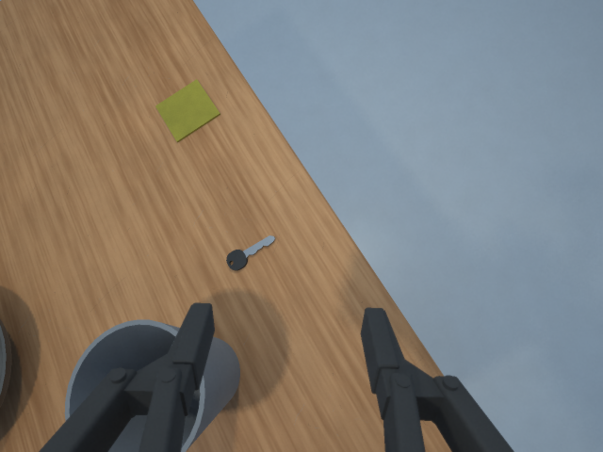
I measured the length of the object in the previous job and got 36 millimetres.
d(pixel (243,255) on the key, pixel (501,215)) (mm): 1063
